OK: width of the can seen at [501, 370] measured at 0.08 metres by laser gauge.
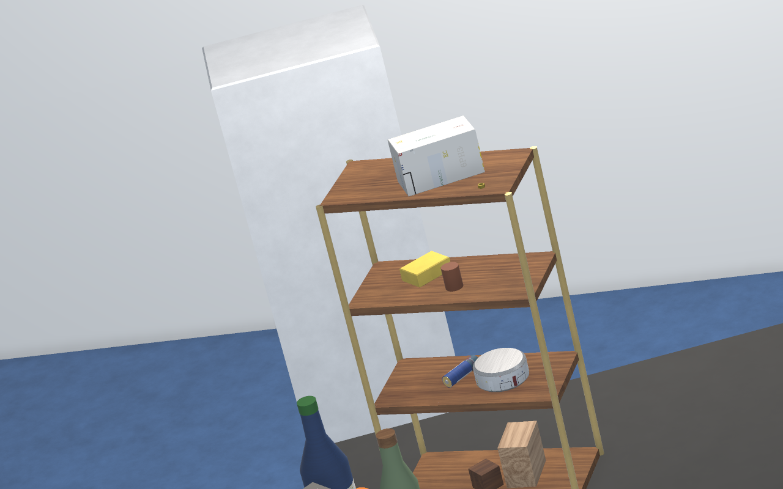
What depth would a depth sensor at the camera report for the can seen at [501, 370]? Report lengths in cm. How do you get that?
Physical size ≈ 8.0 cm (given)
Edge pixels: (474, 376), (526, 363)
Size in the image = √((526 - 474)² + (376 - 363)²) = 54 px
Focal length ≈ 2690 px
Depth = focal length · physical size / size in the image = 2690 · 8.0 / 54 = 398.5 cm
